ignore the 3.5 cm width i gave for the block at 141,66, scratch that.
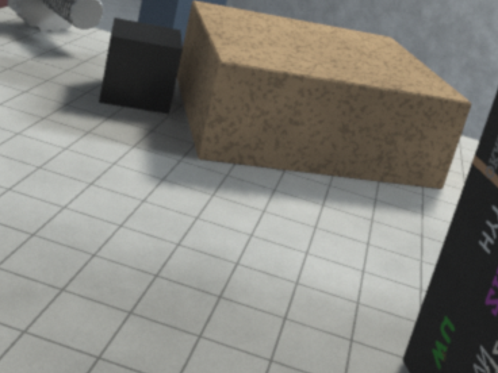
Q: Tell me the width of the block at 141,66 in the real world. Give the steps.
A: Depth: about 34.2 cm
Opposite edges: (106, 60), (176, 72)
Apparent span = sqrt((176 - 106)^2 + (72 - 60)^2) = 71 px
Focal length: about 730 px
Physical span = depth * apparent span / focal length = 34.2 * 71 / 730 = 3.3 cm
